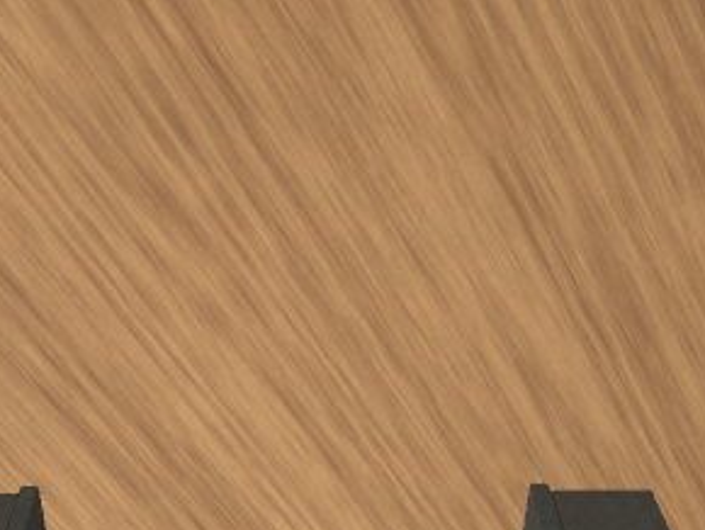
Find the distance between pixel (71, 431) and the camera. Around 38.3 centimeters.
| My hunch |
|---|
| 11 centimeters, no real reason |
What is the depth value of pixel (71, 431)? Around 38.3 centimeters.
